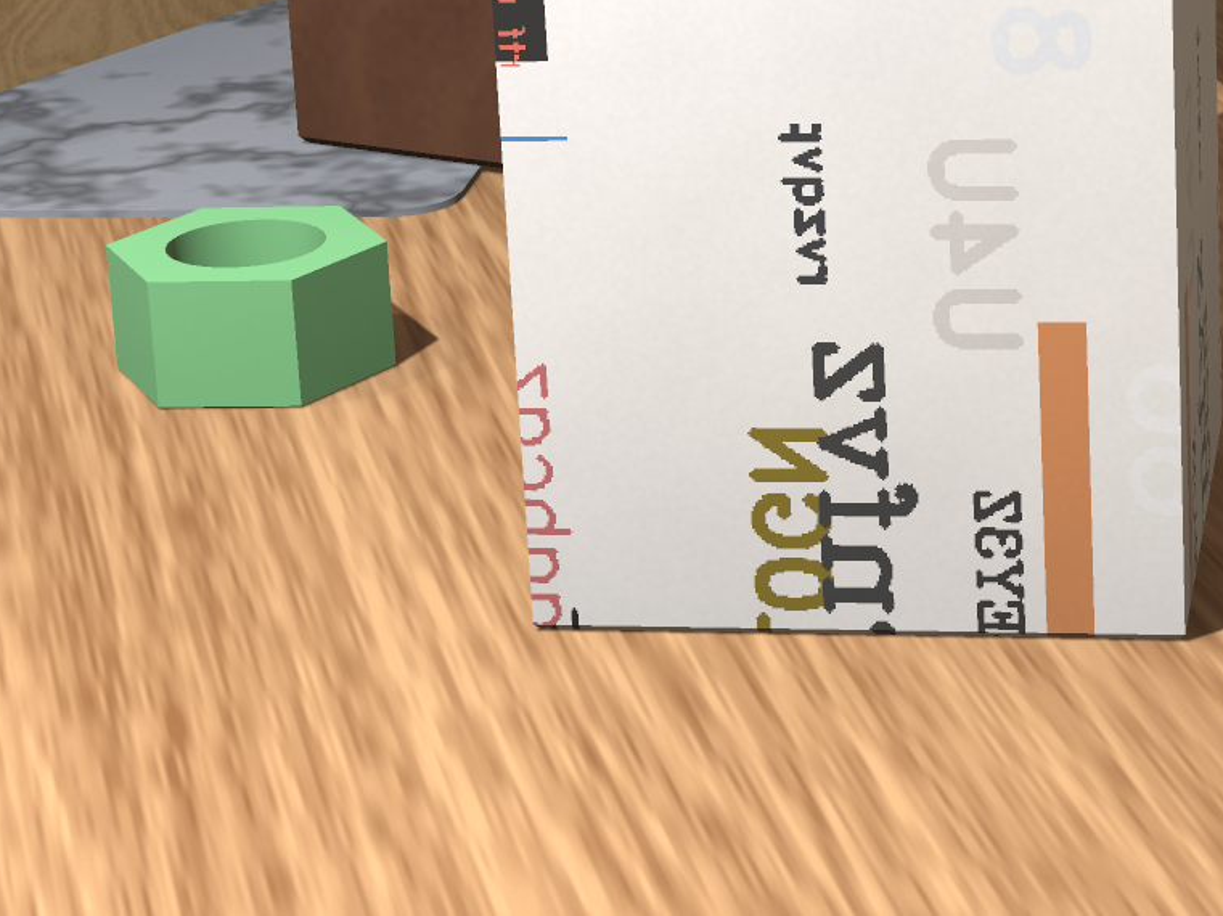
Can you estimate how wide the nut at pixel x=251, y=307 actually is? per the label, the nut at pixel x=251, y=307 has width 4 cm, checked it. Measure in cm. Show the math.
Physical size = 4.0 cm (from the question)
No estimate is needed, so the answer is 4.0 cm.
